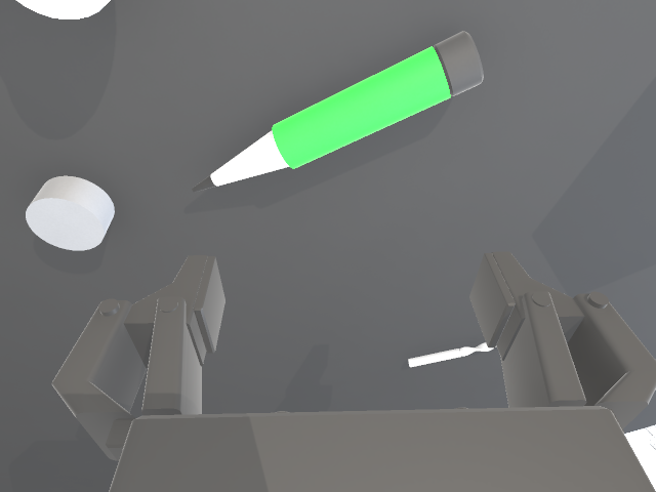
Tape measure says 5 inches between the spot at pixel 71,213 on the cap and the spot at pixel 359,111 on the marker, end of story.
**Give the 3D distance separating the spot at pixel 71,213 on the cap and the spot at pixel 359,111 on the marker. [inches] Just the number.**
5

